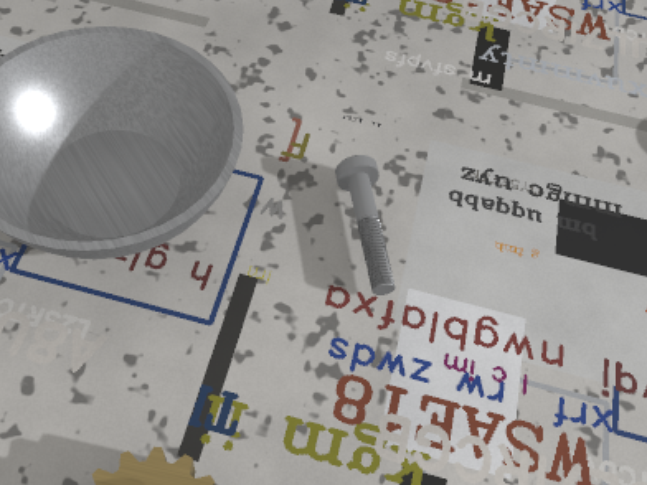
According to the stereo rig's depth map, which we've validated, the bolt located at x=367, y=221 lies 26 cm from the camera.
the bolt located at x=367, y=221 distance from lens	26 cm
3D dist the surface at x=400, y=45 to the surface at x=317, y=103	5.6 cm
